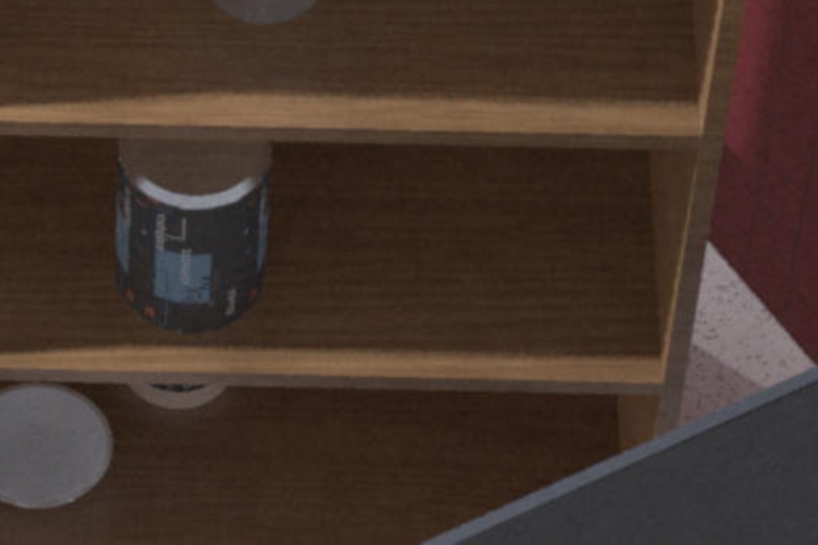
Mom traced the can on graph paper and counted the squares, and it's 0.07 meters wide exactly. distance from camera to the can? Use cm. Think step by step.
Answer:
True span ≈ 7.0 cm (as stated)
Edge pixels: (116, 234), (265, 238)
Span in pixels = √((265 − 116)² + (238 − 234)²) = 149 px
Focal length ≈ 5320 px
Depth = focal length × true span / span in pixels = 5320 × 7.0 / 149 = 249.9 cm
